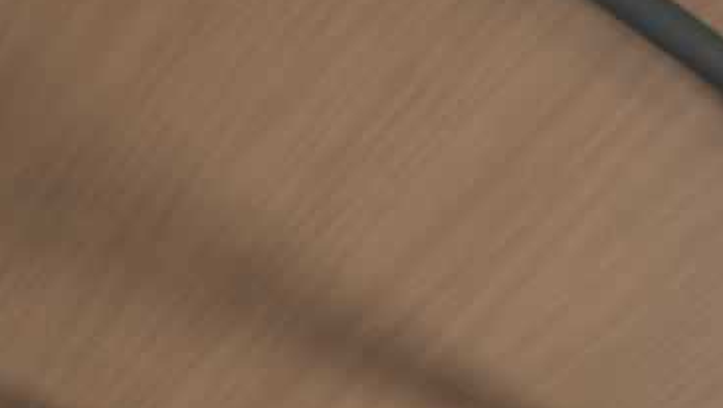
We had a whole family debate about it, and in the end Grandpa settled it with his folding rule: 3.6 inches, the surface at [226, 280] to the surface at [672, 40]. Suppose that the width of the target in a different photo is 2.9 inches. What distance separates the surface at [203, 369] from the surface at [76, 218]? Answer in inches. roughly 1.6 inches
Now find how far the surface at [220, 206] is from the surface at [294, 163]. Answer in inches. roughly 0.7 inches
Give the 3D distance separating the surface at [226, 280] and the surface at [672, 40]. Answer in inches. 3.6 inches
